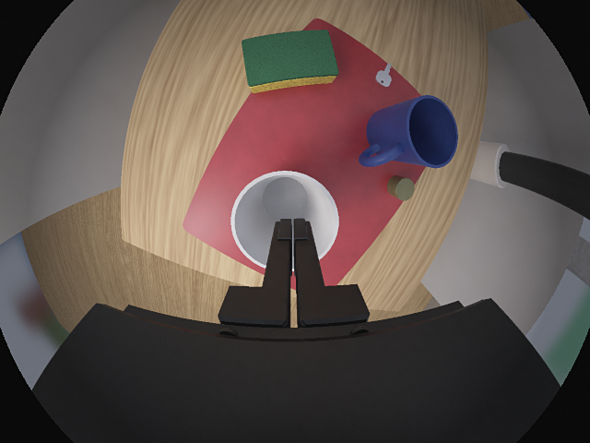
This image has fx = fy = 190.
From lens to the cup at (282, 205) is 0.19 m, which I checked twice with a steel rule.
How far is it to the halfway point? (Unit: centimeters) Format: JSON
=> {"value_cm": 9.5}
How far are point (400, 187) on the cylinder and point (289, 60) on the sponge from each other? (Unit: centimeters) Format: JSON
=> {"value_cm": 15.6}
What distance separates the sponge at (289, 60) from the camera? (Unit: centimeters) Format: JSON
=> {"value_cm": 12.2}
